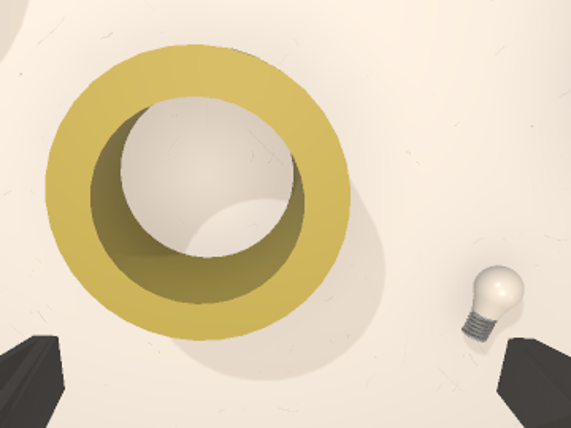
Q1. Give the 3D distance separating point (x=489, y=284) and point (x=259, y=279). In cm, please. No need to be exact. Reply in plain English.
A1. Going straight from point (x=489, y=284) to point (x=259, y=279) covers 10 centimetres.

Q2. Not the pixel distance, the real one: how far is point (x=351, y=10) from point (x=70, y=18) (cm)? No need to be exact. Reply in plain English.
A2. Measured in 3D, the distance from point (x=351, y=10) to point (x=70, y=18) is 11 centimetres.

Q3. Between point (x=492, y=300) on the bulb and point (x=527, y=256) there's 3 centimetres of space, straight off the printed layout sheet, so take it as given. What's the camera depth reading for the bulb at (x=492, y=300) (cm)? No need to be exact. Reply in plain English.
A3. The distance from the camera to the bulb at (x=492, y=300) is 23 centimetres.

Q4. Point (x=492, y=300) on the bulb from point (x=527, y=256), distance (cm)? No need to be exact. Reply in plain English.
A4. As the crow flies, point (x=492, y=300) on the bulb to point (x=527, y=256) is 3 centimetres.

